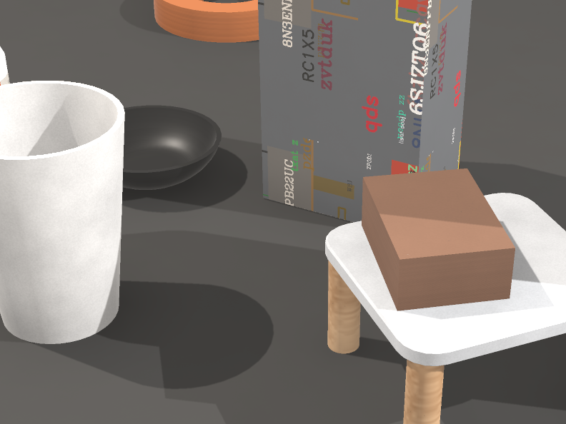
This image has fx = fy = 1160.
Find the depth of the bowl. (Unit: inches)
28.4 inches
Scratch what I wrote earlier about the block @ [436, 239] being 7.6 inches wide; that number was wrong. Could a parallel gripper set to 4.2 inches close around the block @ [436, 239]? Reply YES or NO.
YES
